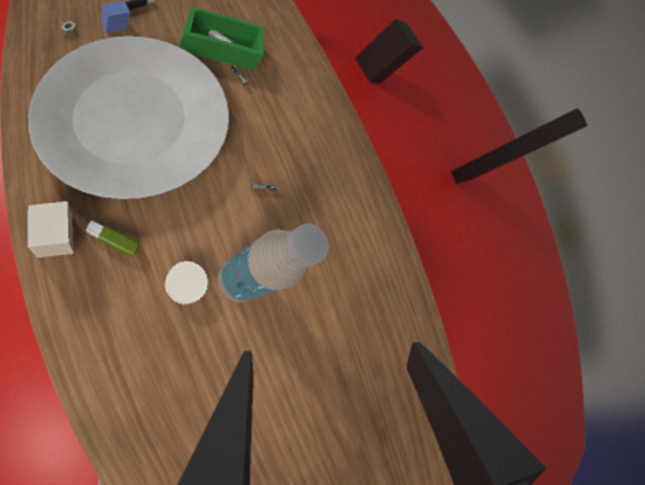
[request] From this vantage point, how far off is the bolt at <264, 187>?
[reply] about 40.4 centimetres
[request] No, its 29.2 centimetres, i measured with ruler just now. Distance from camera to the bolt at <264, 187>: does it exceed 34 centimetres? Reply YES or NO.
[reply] NO
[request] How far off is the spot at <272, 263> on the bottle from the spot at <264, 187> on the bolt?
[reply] about 12.6 centimetres
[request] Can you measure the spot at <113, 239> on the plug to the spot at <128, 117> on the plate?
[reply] about 11.1 centimetres
